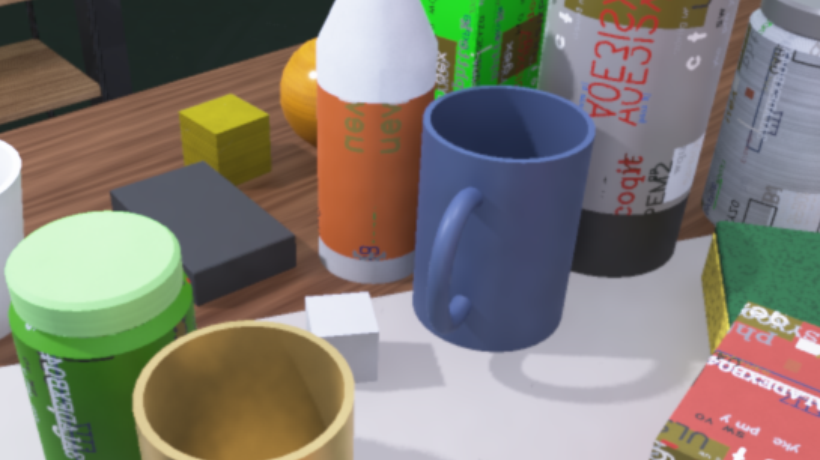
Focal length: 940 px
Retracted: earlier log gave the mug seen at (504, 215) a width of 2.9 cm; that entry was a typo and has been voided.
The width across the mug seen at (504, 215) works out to 7.3 cm.
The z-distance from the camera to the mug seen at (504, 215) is 40.5 cm.
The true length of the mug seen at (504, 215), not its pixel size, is 12.7 cm.
